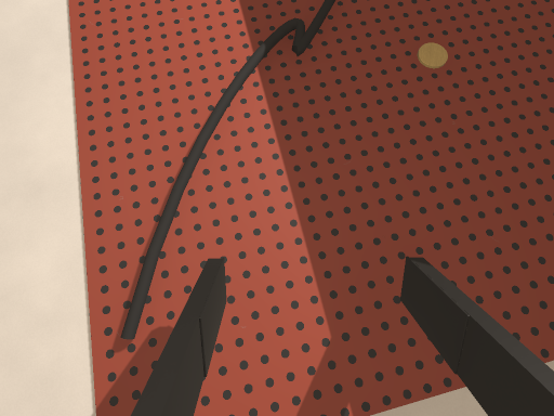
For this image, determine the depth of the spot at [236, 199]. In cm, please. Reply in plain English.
The camera is 16 centimetres from the spot at [236, 199].
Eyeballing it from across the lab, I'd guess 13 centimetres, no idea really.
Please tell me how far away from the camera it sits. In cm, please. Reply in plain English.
It's about 16 centimetres away.
